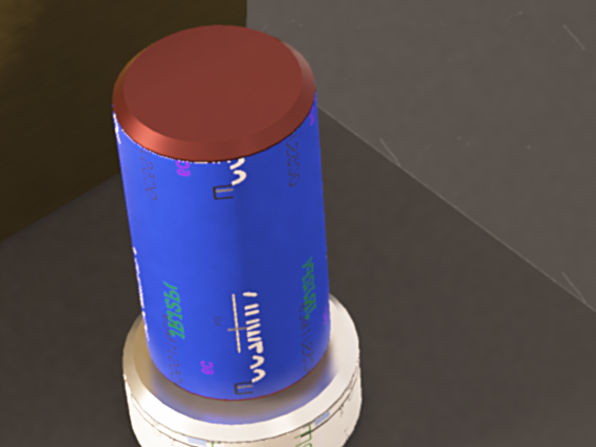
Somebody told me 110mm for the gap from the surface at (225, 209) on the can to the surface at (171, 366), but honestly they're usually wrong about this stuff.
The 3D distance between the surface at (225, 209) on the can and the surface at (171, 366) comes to 87mm.
